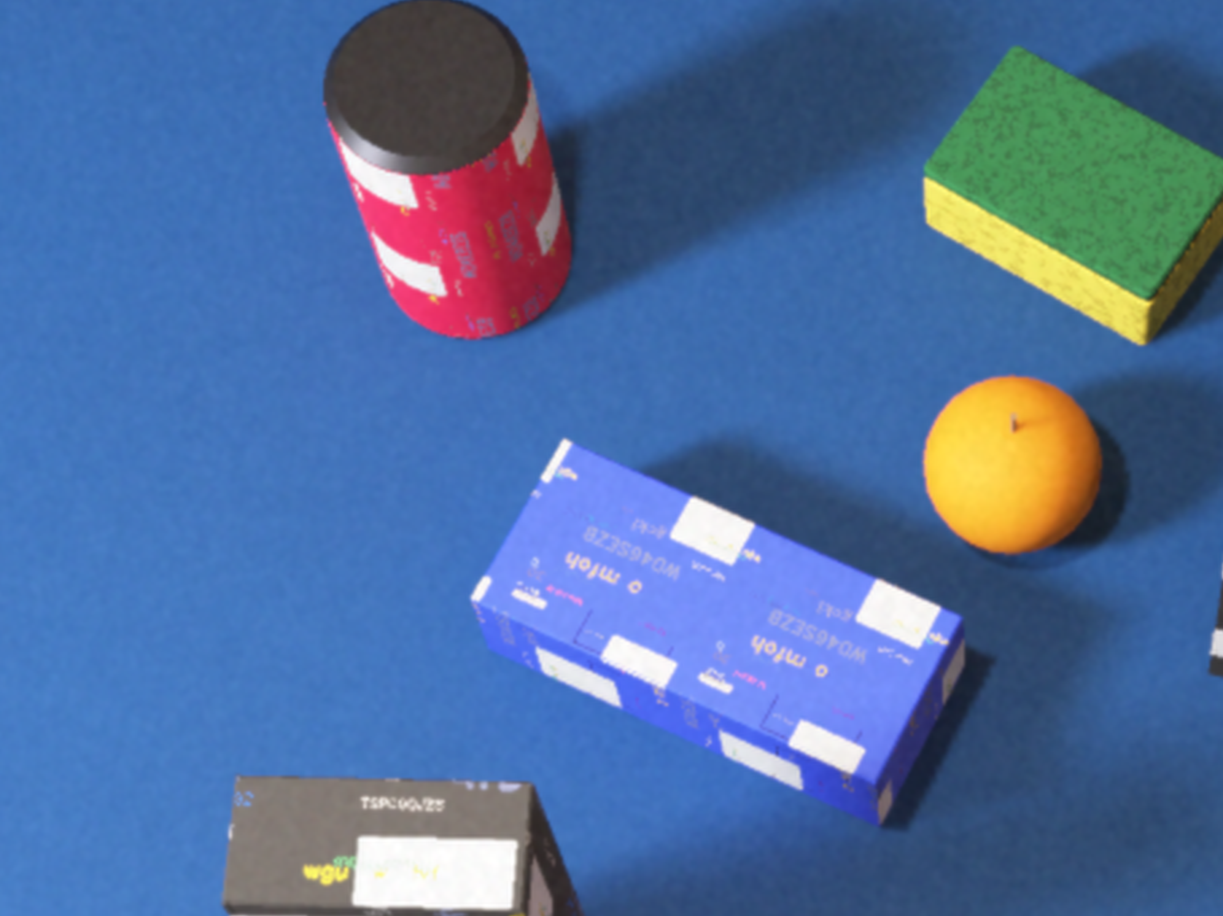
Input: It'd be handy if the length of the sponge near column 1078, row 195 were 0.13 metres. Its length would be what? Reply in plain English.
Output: 0.098 metres or so.
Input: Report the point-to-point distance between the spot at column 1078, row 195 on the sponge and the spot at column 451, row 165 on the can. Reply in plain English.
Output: About 0.219 metres.
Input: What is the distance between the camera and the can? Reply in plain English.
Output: It's 1.082 metres away.
